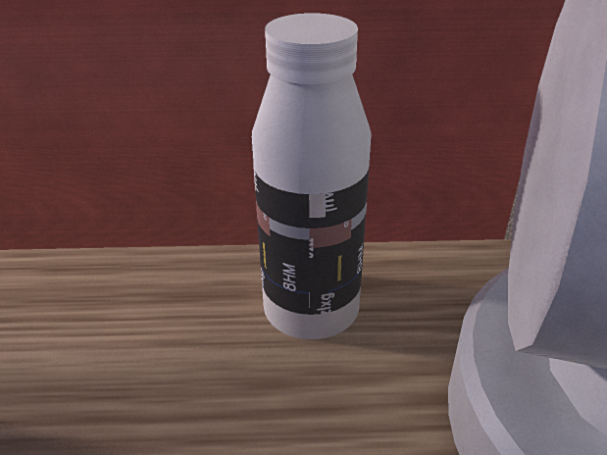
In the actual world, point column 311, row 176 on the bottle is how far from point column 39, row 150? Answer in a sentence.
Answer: Taking depth into account, point column 311, row 176 on the bottle and point column 39, row 150 are 50.6 cm apart.
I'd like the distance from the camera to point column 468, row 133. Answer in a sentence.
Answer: Relative to the camera, point column 468, row 133 sits at a depth of 61.4 cm.
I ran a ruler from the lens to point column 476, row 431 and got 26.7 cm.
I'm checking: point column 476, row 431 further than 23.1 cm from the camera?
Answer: Yes
